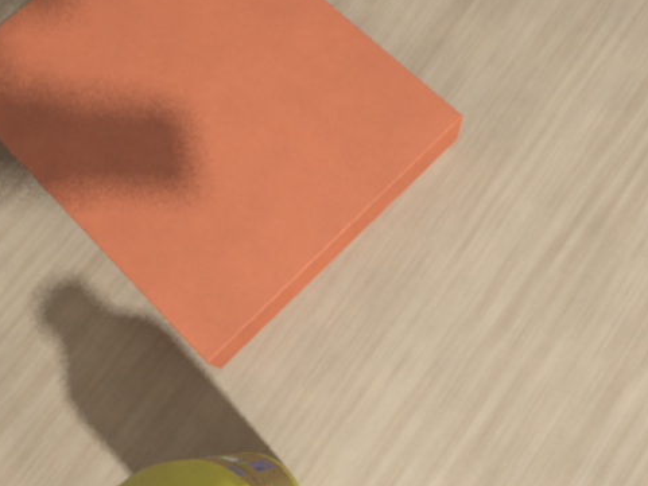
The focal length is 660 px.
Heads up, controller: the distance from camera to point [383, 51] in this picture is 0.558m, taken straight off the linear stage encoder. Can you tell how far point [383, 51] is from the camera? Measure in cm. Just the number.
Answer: 55.8
